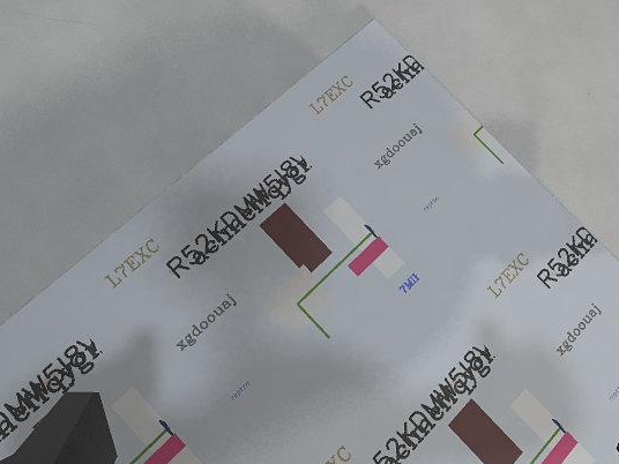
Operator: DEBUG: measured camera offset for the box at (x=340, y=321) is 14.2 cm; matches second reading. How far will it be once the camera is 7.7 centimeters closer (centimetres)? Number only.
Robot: 6.5
